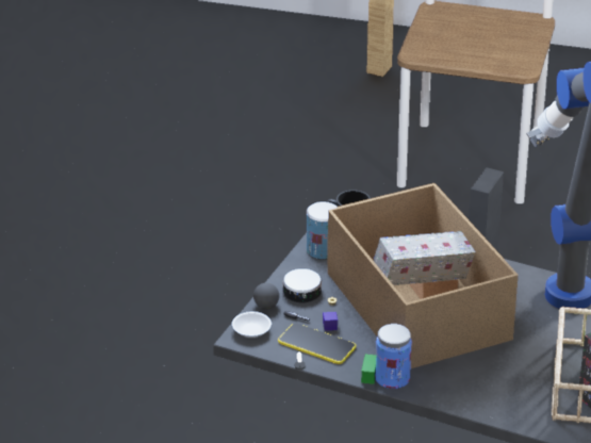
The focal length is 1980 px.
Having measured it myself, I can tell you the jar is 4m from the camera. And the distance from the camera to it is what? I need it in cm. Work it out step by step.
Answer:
Distance ≈ 400.0 cm (your figure)
No estimate is needed, so the answer is 400.0 cm.
